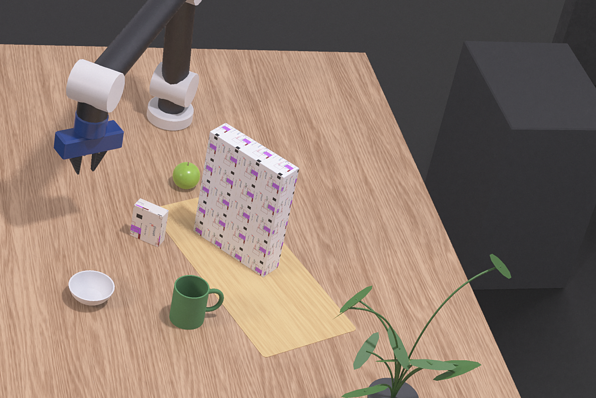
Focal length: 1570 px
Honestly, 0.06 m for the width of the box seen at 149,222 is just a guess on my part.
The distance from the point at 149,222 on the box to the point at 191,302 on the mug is 0.29 m.
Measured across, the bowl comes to 0.09 m.
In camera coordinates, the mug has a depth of 3.21 m.
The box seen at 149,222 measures 0.08 m across.
